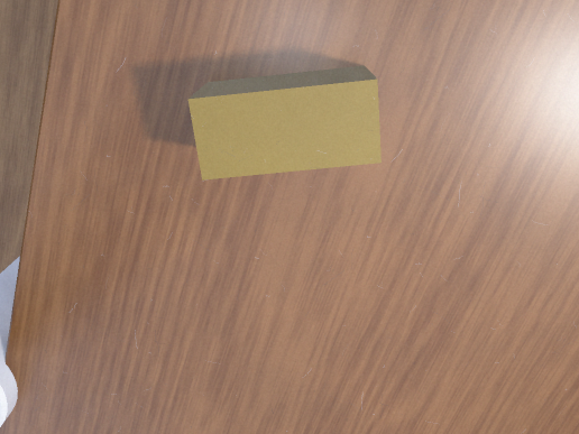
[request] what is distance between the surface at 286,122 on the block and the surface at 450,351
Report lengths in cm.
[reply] 24.2
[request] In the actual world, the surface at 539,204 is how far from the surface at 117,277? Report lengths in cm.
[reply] 31.1
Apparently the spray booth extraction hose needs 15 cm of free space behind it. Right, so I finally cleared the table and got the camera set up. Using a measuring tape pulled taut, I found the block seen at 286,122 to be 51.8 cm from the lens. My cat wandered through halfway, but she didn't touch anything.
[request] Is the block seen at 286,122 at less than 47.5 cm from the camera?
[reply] No.
